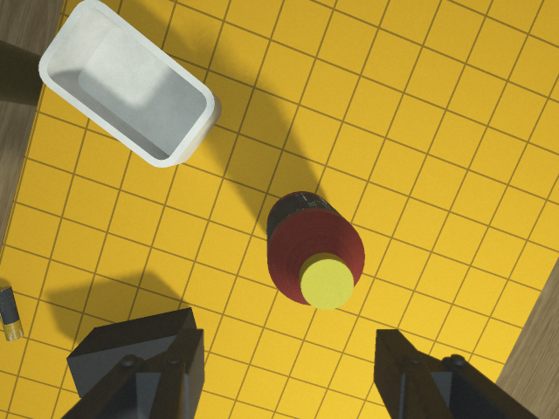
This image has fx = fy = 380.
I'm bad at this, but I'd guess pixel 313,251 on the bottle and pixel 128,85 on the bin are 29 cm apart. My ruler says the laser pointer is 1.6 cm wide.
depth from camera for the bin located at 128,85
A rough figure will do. Approx. 33 cm
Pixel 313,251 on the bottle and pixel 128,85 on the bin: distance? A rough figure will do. Approx. 23 cm
